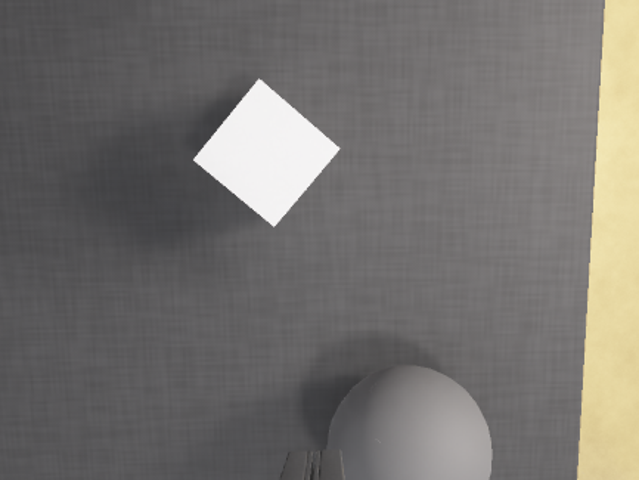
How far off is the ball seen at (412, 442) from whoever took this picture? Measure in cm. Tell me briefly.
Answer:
The camera is 20.5 centimeters from the ball seen at (412, 442).
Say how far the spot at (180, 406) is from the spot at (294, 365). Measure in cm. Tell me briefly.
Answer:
approx 5.5 centimeters
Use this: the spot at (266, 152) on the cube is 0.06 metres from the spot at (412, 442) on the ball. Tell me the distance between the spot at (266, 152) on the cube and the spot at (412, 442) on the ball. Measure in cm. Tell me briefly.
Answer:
Straight line: 6 centimeters.
